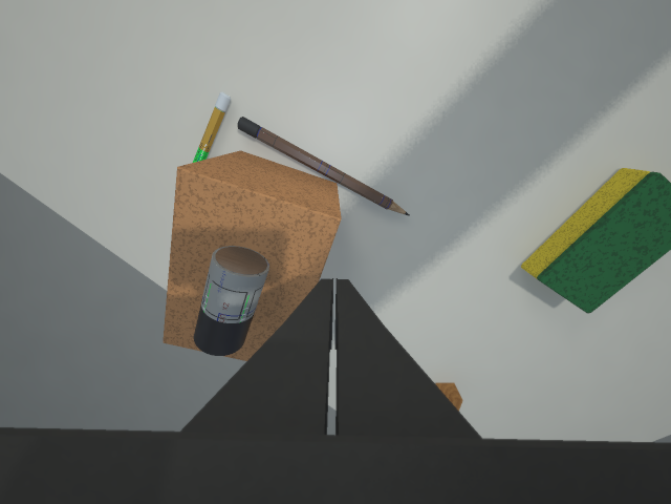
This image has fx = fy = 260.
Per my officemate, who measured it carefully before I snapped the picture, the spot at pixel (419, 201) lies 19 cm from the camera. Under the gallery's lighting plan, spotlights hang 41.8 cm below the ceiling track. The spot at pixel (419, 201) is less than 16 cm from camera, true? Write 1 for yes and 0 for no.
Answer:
0
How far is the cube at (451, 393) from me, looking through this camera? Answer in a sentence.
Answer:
It's 26 cm away.
